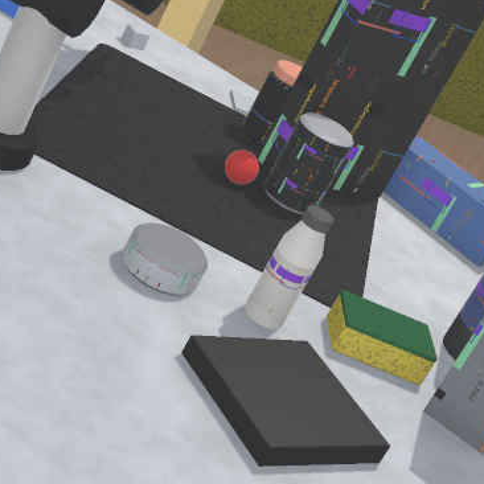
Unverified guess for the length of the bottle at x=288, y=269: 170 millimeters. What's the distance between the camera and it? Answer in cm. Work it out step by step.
Actual size ≈ 13.7 cm
Edges: (258, 323), (323, 210)
Size in the image = √((323 − 258)² + (323 − 210)²) = 130 px
Focal length ≈ 1310 px
Depth = focal length × actual size / size in the image = 1310 × 13.7 / 130 = 138.1 cm
